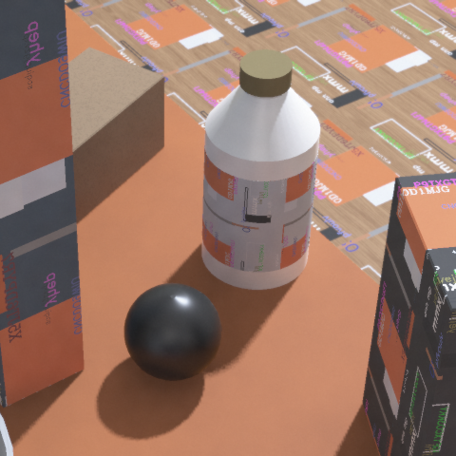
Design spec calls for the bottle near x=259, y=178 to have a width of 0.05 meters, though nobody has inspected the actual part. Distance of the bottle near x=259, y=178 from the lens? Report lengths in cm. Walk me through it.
Real size ≈ 6.6 cm
Edges: (204, 167), (315, 172)
Apparent size = √((315 − 204)² + (172 − 167)²) = 111 px
Focal length ≈ 1350 px
Distance = focal length × real size ÷ apparent size = 1350 × 6.6 ÷ 111 = 80.3 cm
